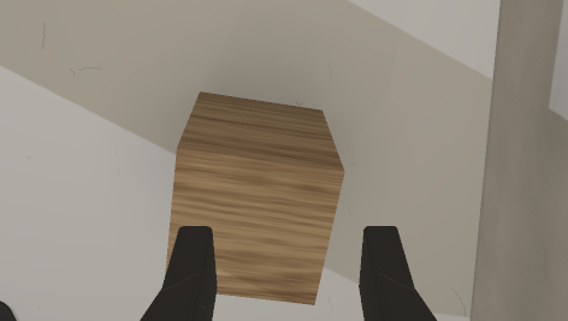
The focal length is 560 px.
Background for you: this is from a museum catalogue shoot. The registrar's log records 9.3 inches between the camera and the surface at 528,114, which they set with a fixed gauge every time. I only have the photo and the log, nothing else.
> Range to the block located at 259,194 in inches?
5.6
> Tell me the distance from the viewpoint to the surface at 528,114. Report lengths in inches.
9.3
